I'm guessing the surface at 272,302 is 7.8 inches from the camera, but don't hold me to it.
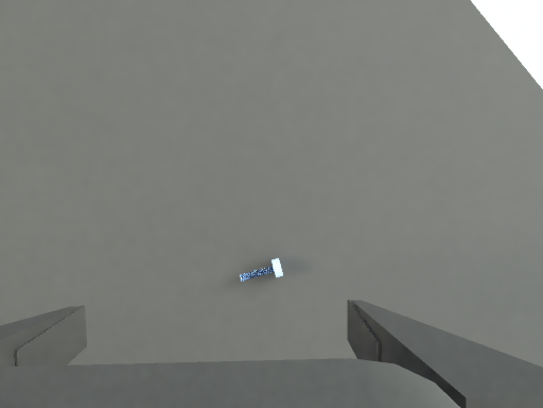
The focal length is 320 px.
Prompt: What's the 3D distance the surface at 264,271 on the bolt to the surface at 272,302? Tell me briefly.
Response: Around 0.8 inches.

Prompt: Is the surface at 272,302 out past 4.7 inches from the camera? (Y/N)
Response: Y

